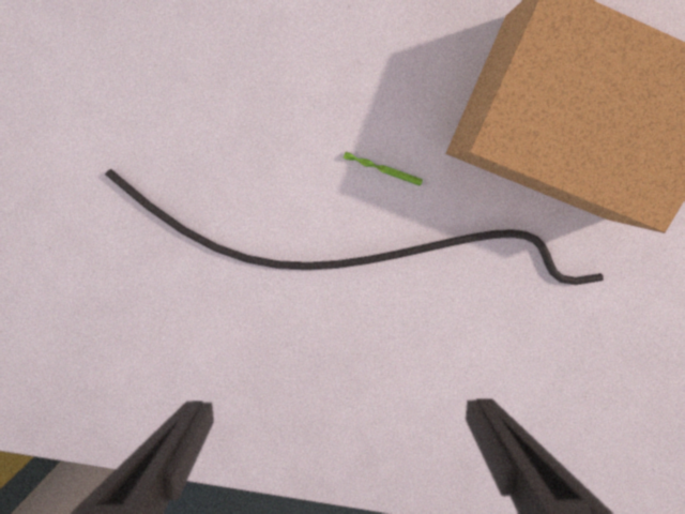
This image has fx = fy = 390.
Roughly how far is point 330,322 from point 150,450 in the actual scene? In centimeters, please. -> approximately 24.2 centimeters
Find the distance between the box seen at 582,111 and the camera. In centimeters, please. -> approximately 21.6 centimeters
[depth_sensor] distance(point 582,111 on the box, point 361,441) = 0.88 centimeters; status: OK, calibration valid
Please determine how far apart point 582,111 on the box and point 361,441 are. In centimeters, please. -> Roughly 28.8 centimeters. The 0.88 centimeters figure must have the wrong number or unit.
